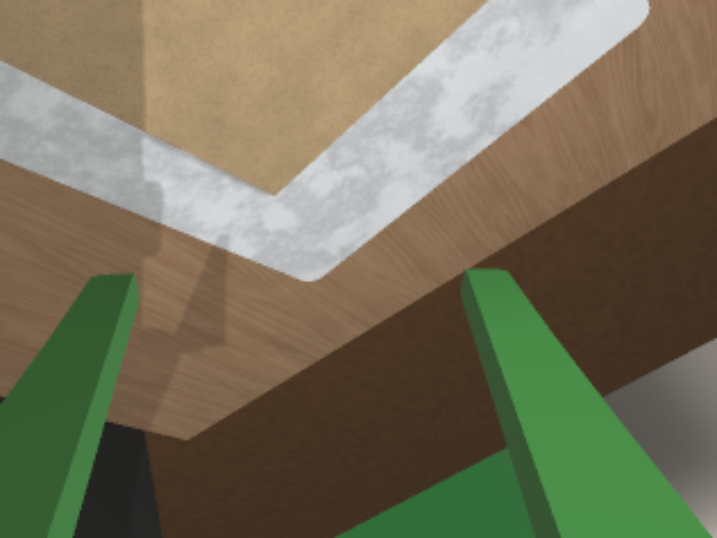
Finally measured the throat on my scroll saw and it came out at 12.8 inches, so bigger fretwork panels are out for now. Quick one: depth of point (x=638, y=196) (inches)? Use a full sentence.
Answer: Along the camera's viewing axis, point (x=638, y=196) is 96.6 inches out.
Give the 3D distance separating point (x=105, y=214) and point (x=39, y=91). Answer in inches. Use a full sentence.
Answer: Point (x=105, y=214) and point (x=39, y=91) are 4.5 inches apart.
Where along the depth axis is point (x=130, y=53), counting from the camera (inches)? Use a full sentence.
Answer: Point (x=130, y=53) is at a depth of 12.8 inches.
